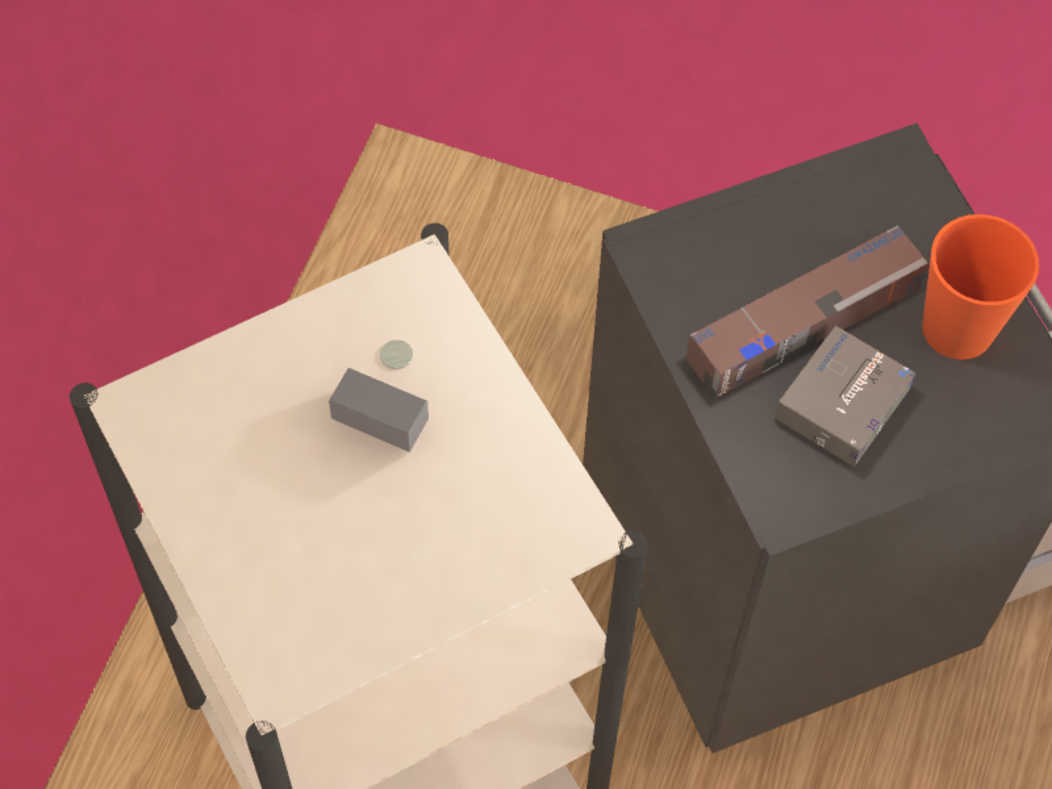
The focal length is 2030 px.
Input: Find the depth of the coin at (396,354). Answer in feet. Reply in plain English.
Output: I'd estimate 4.7 ft.
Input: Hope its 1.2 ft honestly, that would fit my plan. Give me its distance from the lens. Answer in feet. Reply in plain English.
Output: Roughly 4.7 ft from the viewpoint.
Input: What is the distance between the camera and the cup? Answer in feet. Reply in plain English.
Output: I'd say 5.3 ft.
